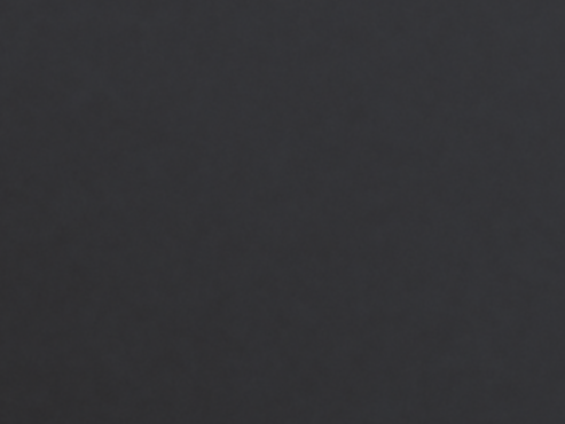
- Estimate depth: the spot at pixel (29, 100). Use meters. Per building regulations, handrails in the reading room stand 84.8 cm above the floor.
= 0.451
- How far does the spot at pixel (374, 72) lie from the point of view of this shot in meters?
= 0.449
